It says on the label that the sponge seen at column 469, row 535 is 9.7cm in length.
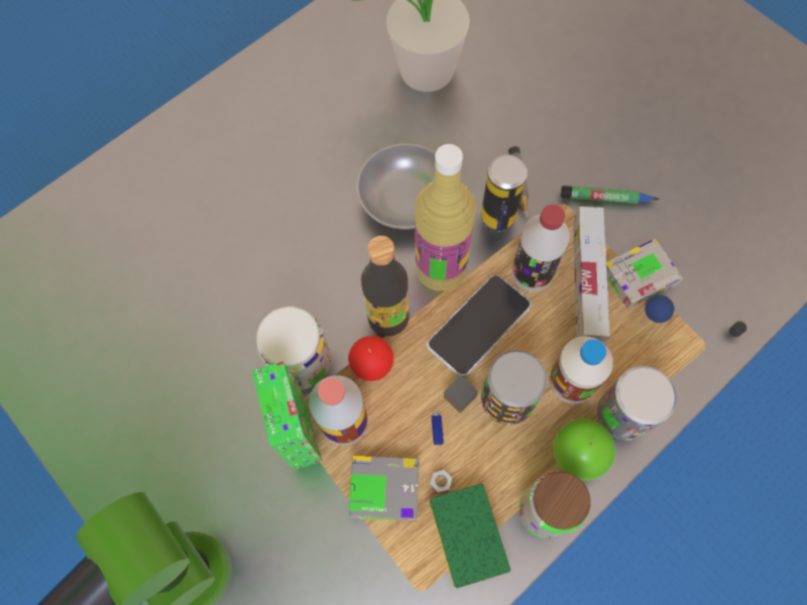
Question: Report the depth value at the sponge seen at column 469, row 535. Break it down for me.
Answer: Physical size: about 9.7 cm (given)
Opposite edges: (456, 491), (482, 580)
Size in pixels = sqrt((482 - 456)^2 + (580 - 491)^2) = 93 px
Focal length: about 740 px
Depth = focal length * physical size / size in pixels = 740 * 9.7 / 93 = 77.2 cm
